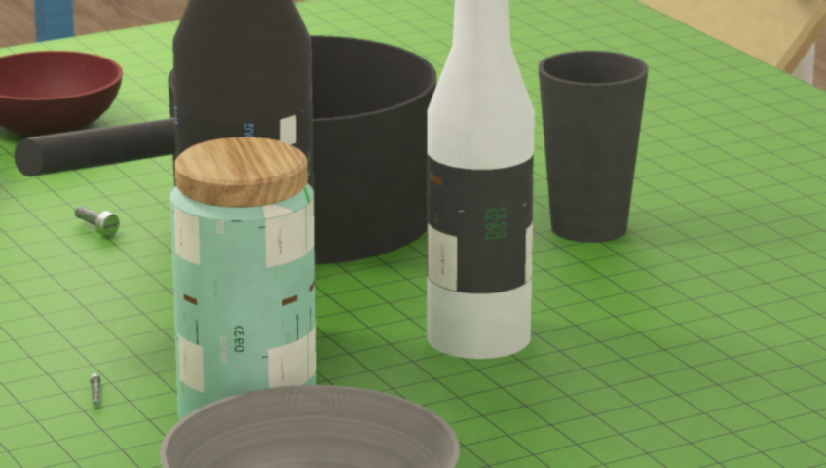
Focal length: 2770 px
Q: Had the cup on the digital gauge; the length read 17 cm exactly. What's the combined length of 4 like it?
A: 68 cm
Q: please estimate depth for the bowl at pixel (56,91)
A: 276 cm
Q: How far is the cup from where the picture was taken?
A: 239 cm
